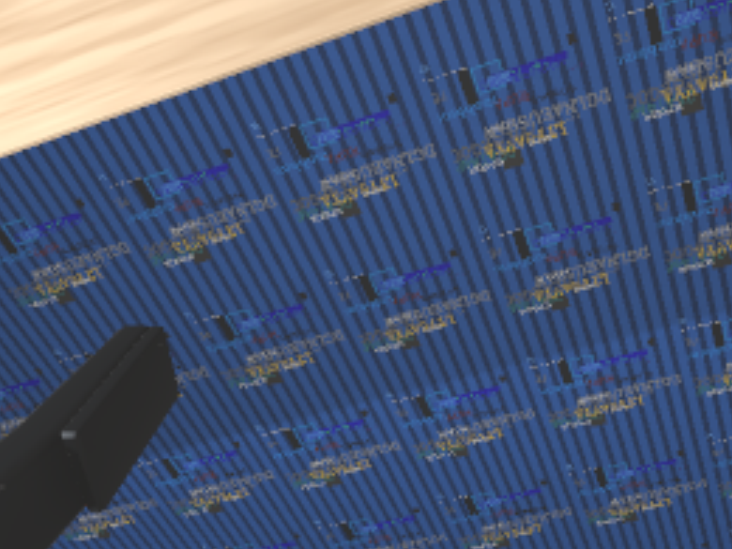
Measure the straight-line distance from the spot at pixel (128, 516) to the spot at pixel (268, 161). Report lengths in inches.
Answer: Around 44.6 inches
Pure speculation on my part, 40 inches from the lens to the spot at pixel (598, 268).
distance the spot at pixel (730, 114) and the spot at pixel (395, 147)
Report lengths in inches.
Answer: Around 24.7 inches
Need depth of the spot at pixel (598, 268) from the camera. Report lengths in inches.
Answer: Around 43.4 inches
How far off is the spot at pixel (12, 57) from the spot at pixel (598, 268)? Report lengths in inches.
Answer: Around 41.5 inches
